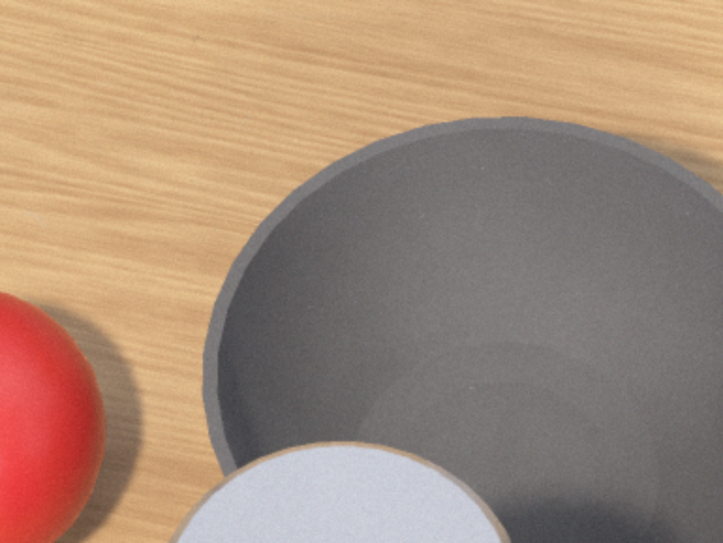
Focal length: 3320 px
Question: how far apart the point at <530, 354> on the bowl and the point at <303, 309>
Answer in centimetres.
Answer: Close to 5.2 centimetres.

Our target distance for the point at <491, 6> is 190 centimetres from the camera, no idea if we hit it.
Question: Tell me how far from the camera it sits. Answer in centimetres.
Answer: It's 76.4 centimetres away.

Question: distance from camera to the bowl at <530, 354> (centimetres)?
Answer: Estimated at 70.9 centimetres.

